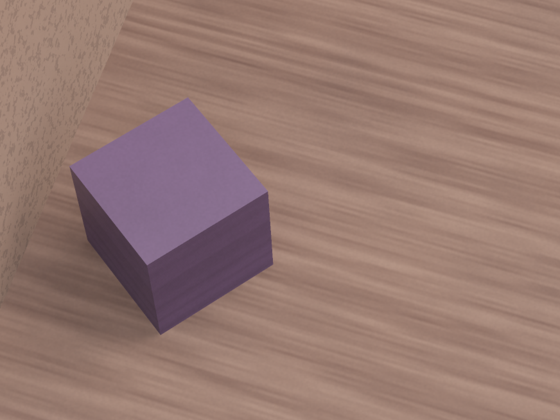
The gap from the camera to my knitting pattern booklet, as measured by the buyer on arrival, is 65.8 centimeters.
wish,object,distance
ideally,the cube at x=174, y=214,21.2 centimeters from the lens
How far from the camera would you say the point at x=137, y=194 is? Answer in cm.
36.7
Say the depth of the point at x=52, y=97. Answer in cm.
39.1
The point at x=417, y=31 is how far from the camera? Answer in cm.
42.6
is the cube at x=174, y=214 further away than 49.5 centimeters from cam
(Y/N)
N.
